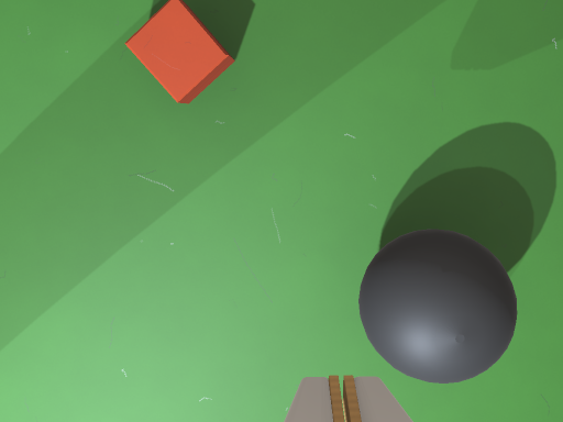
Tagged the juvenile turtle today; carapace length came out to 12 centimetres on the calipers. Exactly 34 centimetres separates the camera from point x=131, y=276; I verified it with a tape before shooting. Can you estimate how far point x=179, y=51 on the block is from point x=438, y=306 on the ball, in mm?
~203 millimeters.
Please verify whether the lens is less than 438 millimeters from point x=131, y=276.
Yes.
